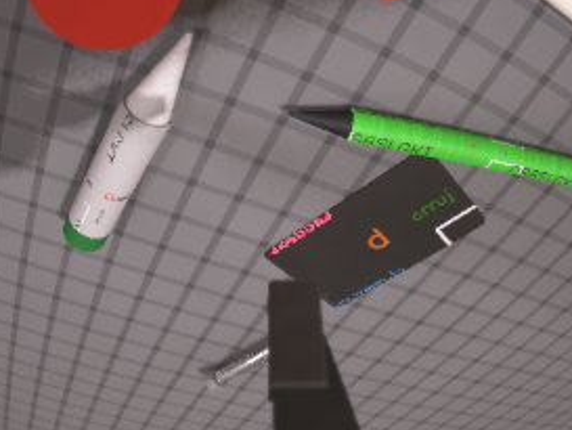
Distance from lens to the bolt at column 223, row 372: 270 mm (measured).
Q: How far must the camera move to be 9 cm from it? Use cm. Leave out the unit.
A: 18
